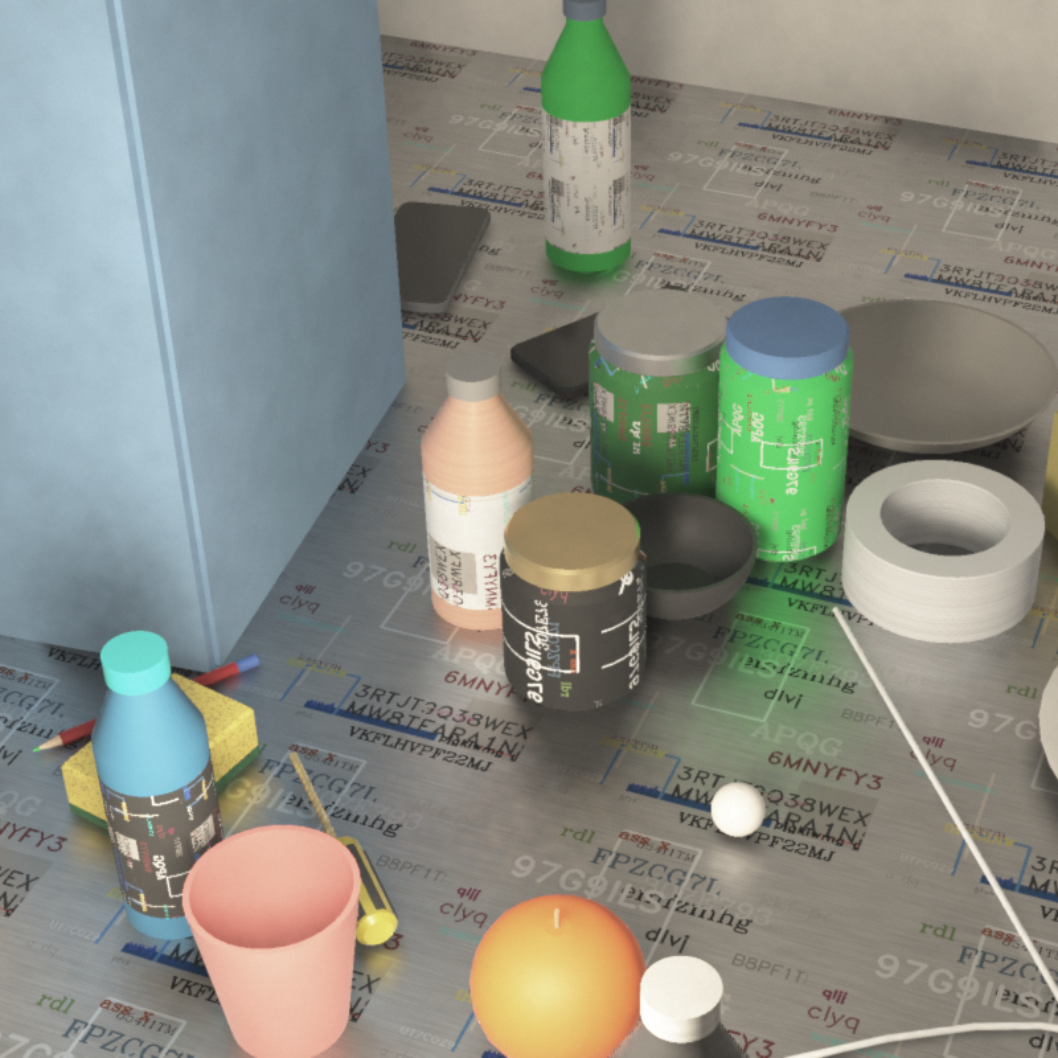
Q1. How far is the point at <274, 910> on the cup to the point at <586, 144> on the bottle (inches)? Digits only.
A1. 27.1

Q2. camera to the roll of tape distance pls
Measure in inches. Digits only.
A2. 48.1

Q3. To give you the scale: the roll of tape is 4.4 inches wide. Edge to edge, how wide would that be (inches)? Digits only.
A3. 4.4

